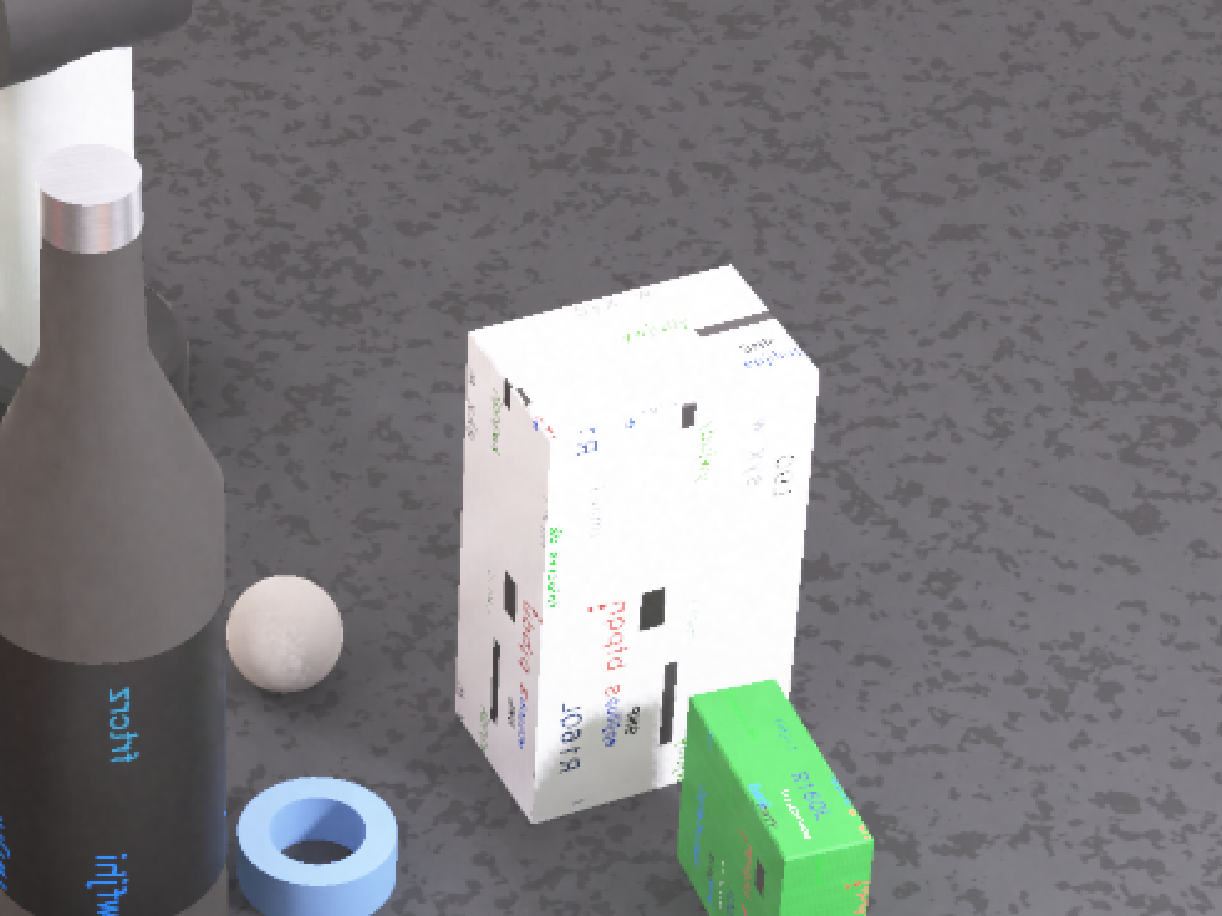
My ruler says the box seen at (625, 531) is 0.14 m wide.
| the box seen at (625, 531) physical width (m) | 0.14 |
